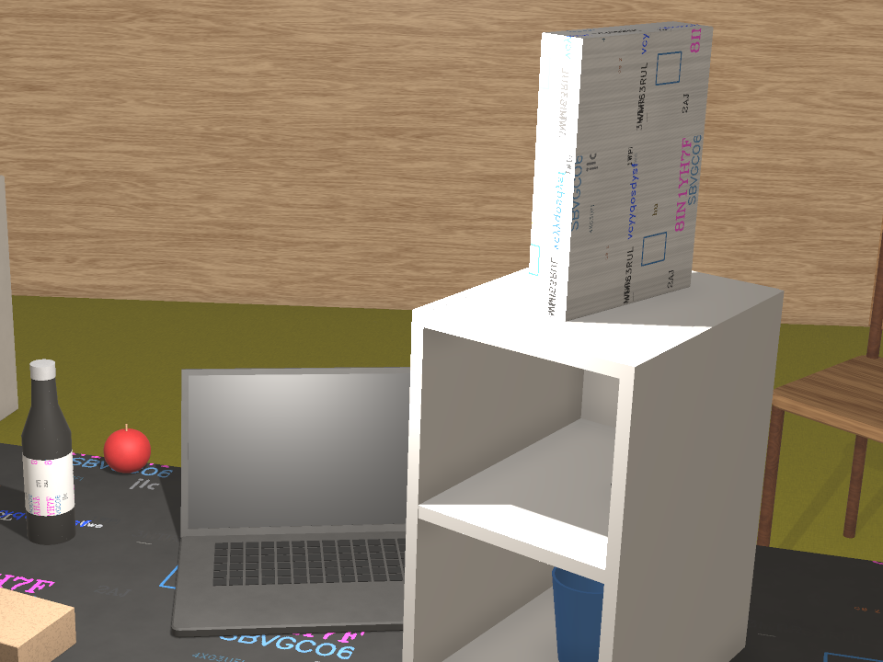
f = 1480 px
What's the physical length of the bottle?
0.24 m
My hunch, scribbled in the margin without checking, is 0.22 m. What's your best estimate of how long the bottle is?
0.24 m
